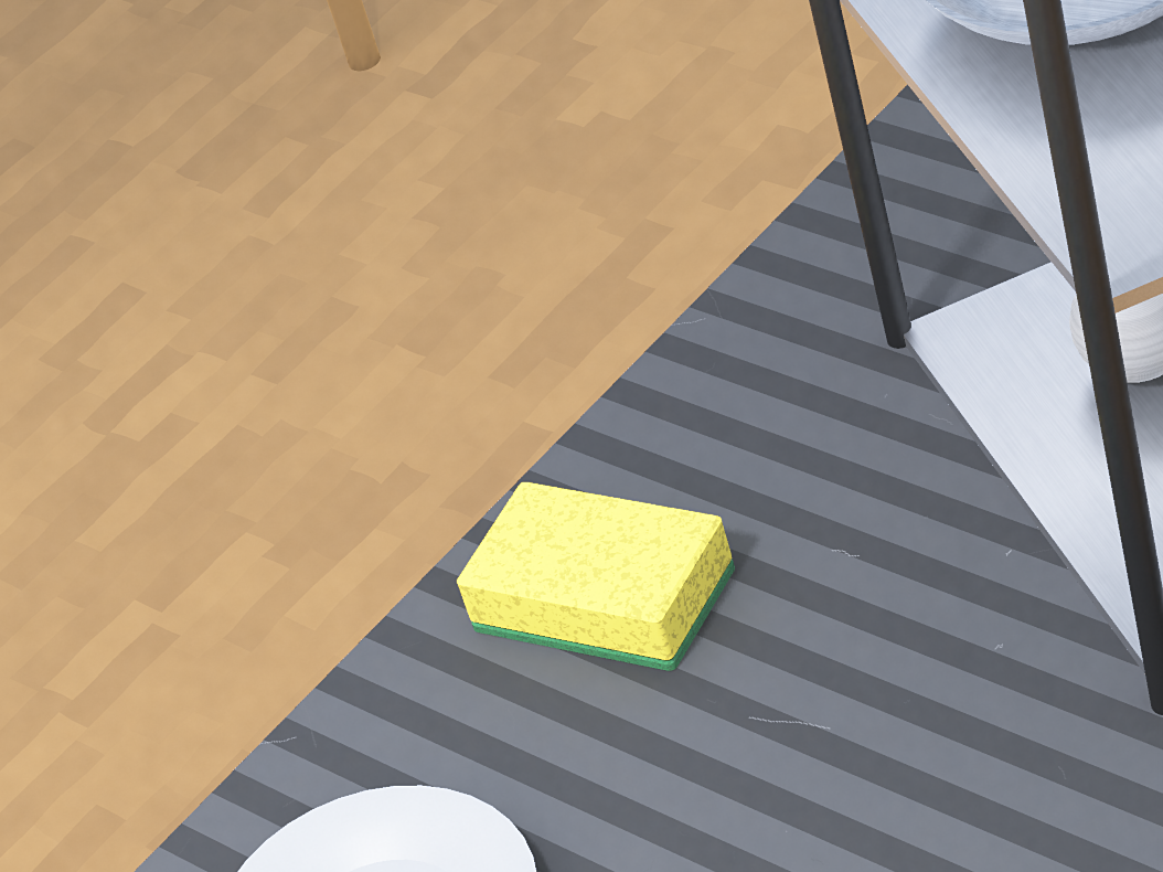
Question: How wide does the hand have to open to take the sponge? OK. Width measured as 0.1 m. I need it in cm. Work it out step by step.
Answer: Physical span ≈ 10.0 cm (given)
There's nothing to calculate: the width is 10.0 cm.
